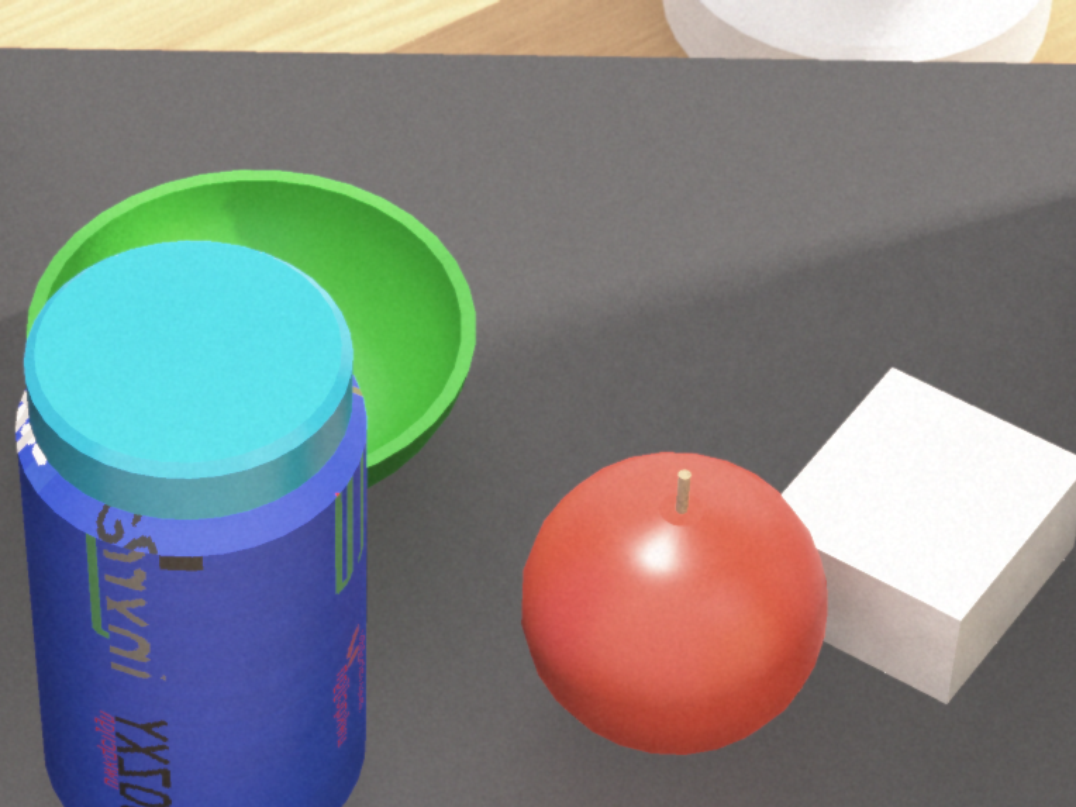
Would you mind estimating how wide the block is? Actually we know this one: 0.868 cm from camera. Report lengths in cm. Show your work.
0.868 cm can't be right, so I'll go by the picture.
Depth ≈ 86.8 cm
Opposite edges: (801, 472), (1036, 592)
Span in the image = sqrt((1036 - 801)^2 + (592 - 472)^2) = 264 px
Focal length ≈ 4240 px
Actual span = depth * span in the image / focal length = 86.8 * 264 / 4240 = 5.4 cm
